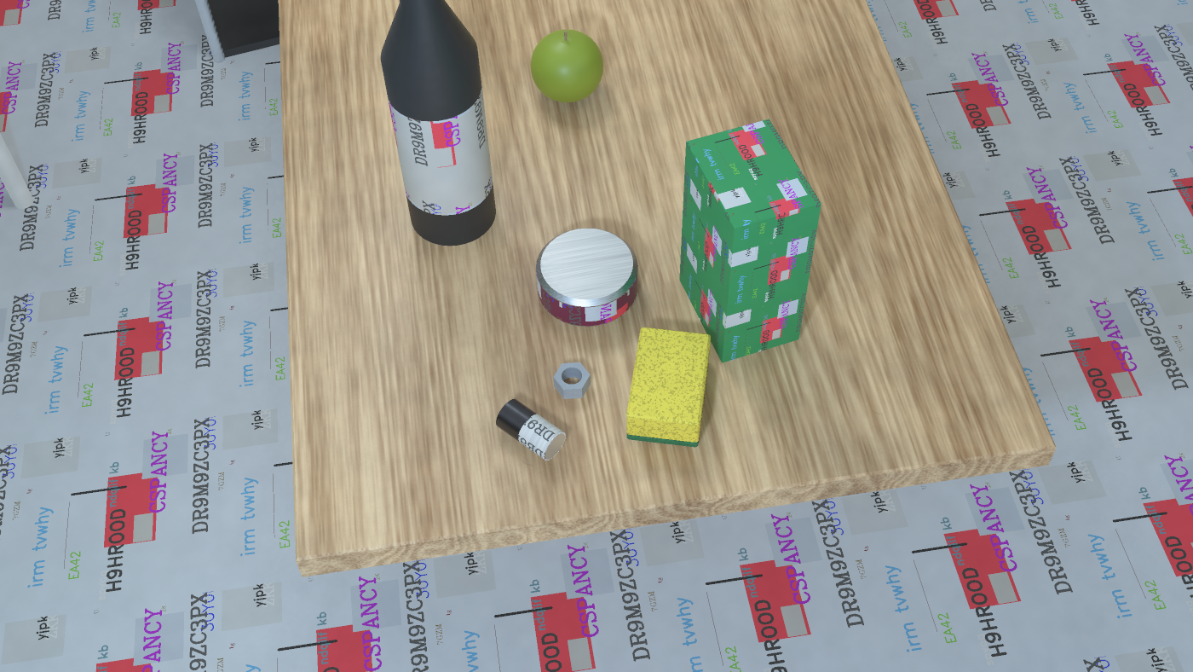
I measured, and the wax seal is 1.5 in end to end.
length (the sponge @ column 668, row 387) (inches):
3.6
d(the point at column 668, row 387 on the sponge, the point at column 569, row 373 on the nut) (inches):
3.5
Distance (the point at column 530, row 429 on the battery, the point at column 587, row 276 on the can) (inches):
5.9
